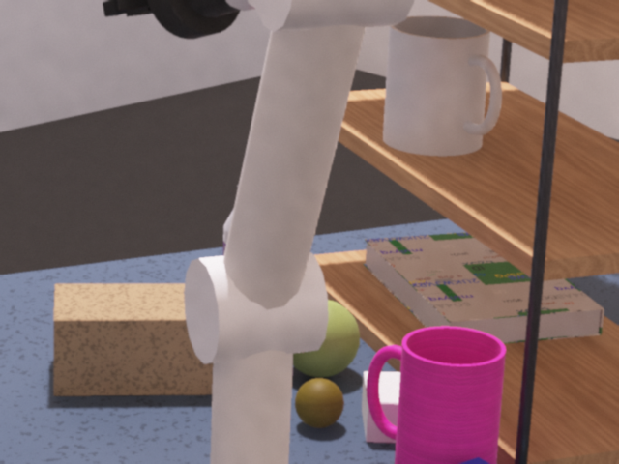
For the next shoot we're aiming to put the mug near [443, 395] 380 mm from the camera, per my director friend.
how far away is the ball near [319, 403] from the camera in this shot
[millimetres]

1503 mm.

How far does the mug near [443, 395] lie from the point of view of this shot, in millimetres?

1379 mm.

